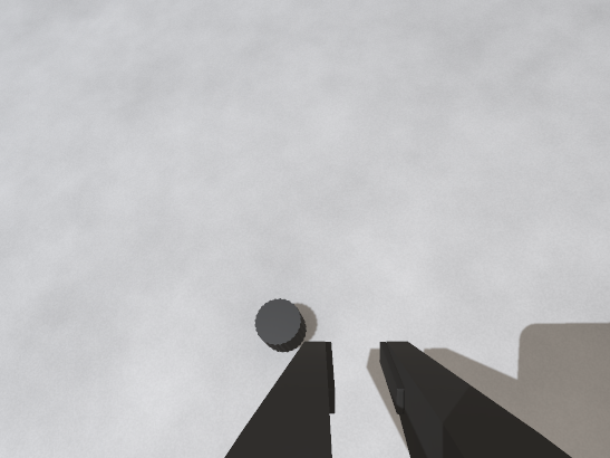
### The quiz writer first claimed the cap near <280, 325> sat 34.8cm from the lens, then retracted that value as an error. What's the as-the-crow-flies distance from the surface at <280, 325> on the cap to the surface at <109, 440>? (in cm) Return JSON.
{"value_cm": 7.7}

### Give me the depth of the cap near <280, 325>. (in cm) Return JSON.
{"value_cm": 16.9}

